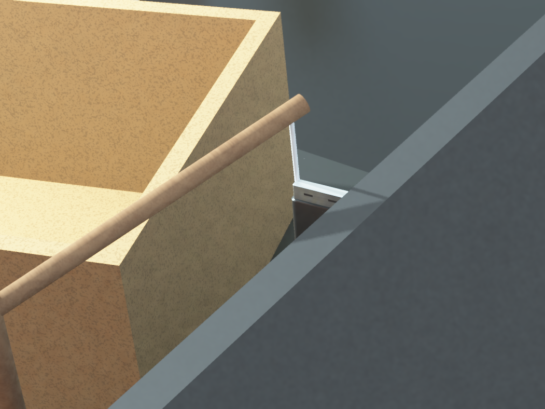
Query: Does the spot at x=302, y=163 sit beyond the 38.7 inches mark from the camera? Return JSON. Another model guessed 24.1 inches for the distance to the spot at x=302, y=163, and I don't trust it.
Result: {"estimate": true}
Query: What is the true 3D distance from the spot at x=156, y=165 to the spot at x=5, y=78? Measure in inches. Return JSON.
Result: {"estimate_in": 5.4}
